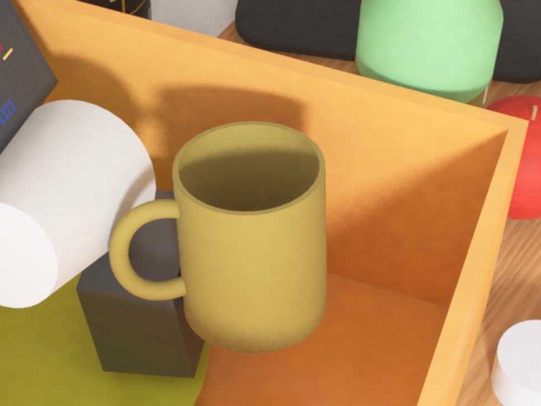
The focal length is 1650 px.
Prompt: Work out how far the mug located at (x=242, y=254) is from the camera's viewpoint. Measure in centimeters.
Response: Approx. 81.6 cm

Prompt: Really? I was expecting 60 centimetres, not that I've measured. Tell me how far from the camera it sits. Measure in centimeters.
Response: Approx. 81.6 cm

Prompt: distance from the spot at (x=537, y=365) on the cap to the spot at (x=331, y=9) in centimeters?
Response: Approx. 31.8 cm

